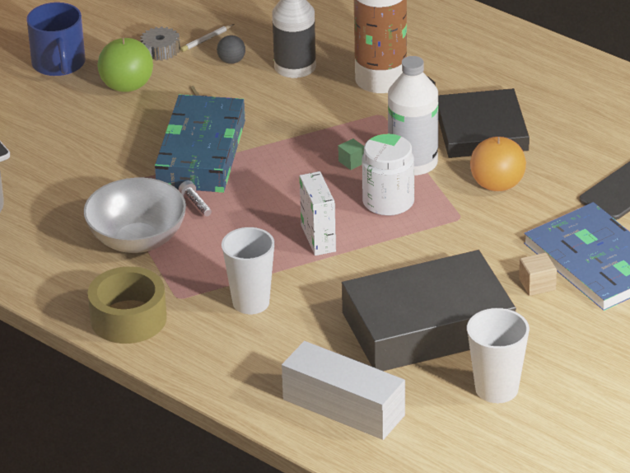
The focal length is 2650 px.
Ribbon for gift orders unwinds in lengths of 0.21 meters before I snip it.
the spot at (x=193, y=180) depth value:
3.67 meters.
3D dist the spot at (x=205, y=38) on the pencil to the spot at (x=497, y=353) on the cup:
0.92 meters.
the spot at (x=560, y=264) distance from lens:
3.51 meters.
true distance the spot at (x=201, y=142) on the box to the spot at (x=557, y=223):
0.51 meters.
